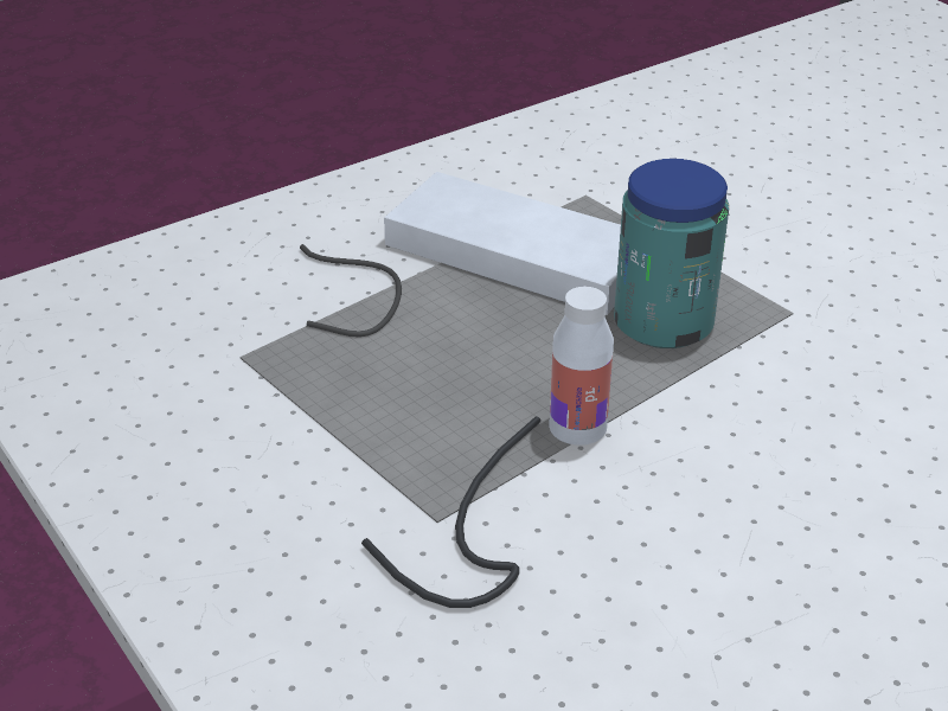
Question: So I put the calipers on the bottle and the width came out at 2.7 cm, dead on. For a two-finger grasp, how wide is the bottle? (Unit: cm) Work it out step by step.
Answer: Real span ≈ 2.7 cm, as given
No estimate is needed, so the answer is 2.7 cm.
